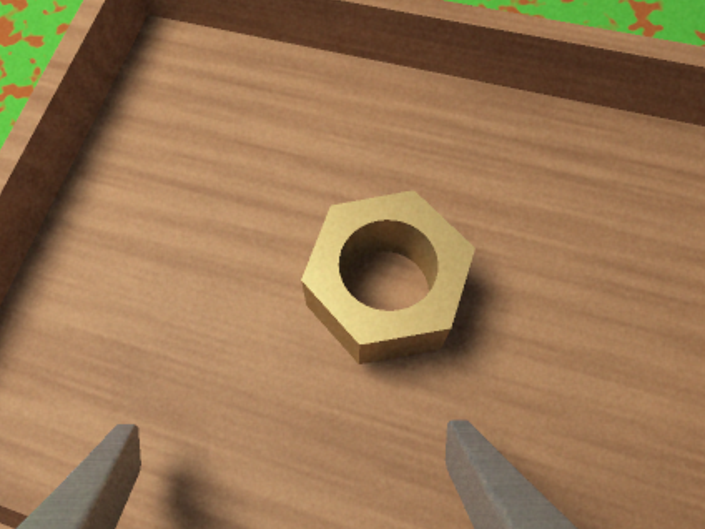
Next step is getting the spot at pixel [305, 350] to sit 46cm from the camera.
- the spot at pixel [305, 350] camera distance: 17cm.
